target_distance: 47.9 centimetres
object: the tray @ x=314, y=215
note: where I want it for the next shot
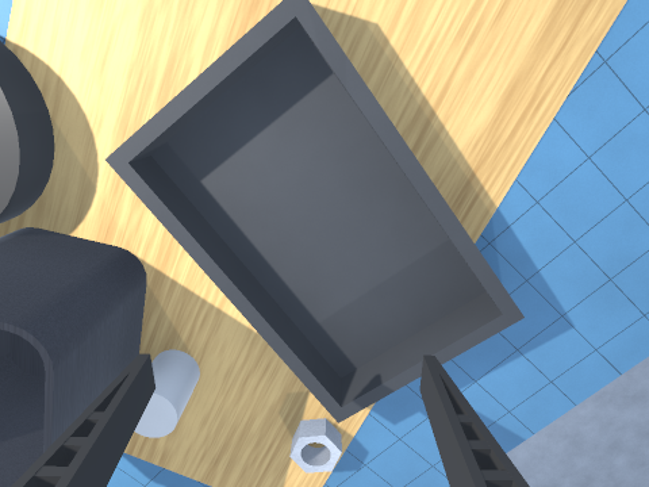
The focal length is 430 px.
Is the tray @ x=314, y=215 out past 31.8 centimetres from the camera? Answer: Nope
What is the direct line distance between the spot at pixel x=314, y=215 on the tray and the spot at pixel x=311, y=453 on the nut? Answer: Just about 14.4 centimetres.
